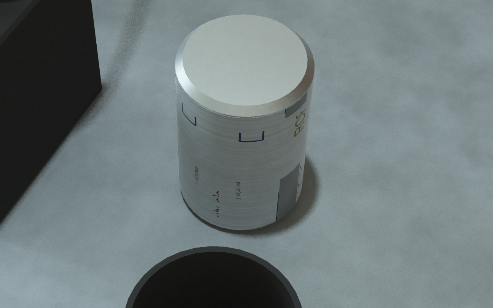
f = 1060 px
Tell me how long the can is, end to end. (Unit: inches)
5
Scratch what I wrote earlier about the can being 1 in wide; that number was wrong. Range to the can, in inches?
21.3
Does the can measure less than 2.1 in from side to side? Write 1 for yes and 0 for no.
0
